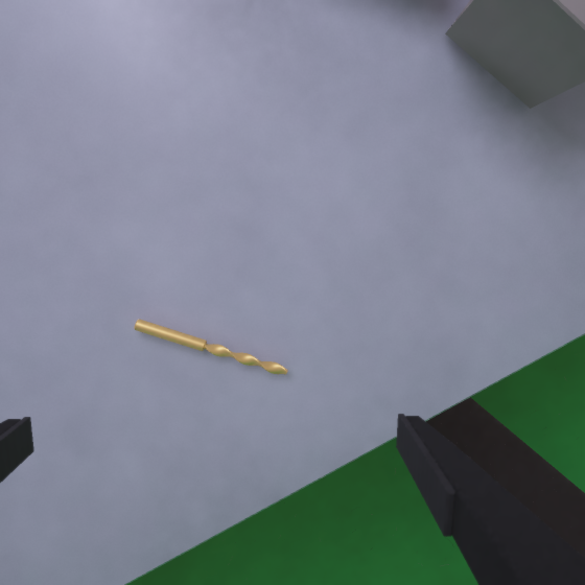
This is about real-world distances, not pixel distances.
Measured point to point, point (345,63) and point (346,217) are 74 mm apart.
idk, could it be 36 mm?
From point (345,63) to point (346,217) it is 74 mm.
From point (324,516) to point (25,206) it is 556 mm.
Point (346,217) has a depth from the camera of 211 mm.
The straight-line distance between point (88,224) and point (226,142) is 80 mm.
